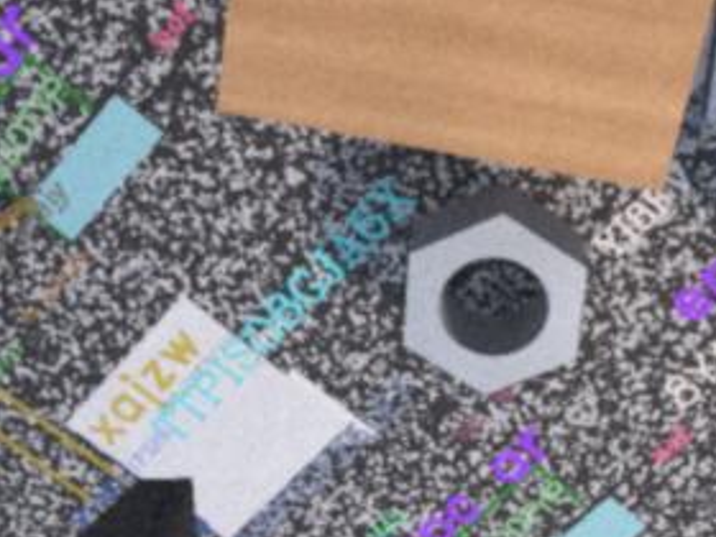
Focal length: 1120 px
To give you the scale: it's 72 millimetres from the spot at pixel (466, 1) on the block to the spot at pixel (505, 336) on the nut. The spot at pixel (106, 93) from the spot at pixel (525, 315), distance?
about 81 millimetres
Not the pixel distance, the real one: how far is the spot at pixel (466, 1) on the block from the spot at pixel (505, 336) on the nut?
72 millimetres
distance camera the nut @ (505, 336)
about 193 millimetres
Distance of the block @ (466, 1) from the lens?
about 138 millimetres
